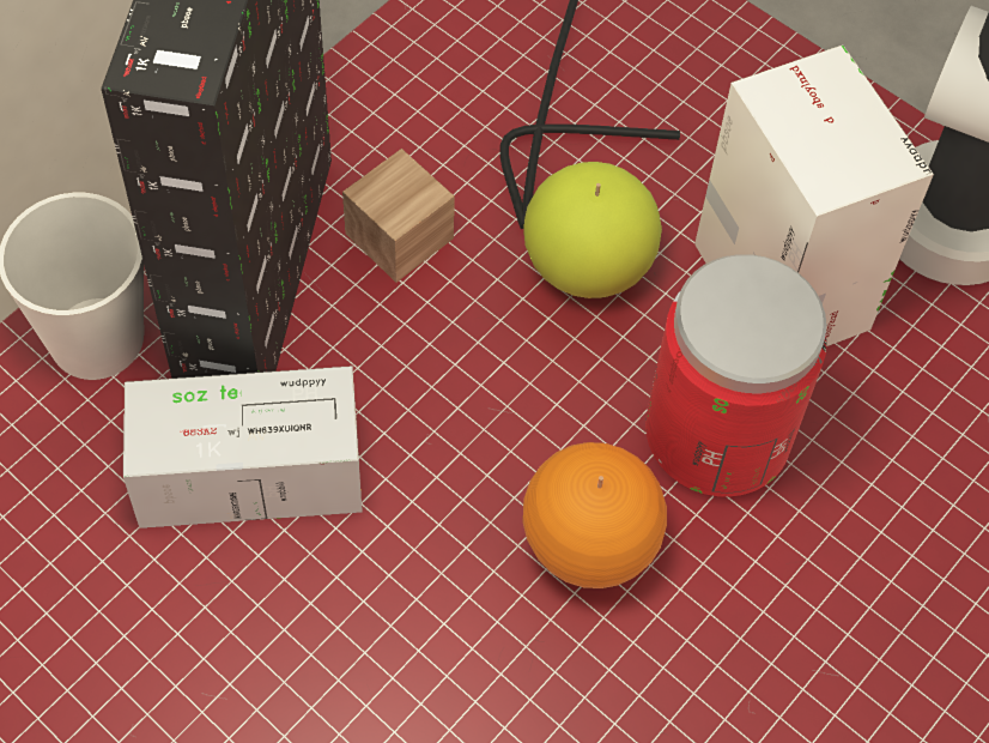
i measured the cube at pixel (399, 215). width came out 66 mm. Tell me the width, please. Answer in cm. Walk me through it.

Actual span ≈ 6.6 cm (given)
No estimate is needed, so the answer is 6.6 cm.
